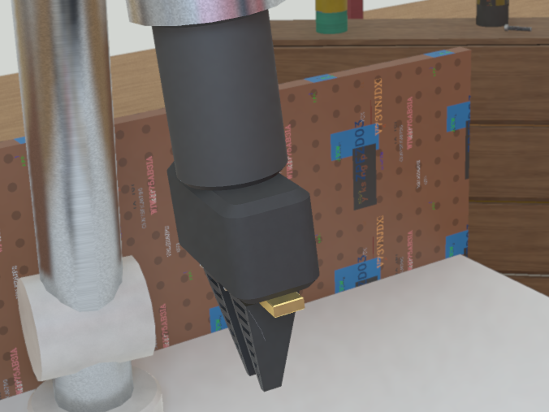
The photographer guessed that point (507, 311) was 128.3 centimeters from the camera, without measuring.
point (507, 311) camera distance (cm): 124.2
